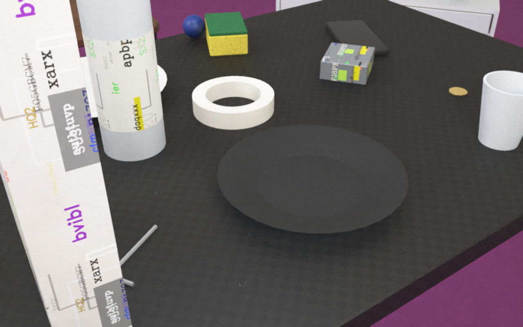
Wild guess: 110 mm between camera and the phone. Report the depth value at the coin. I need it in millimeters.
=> The camera is 814 mm from the coin.
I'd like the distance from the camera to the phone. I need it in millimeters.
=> Roughly 984 mm from the viewpoint.
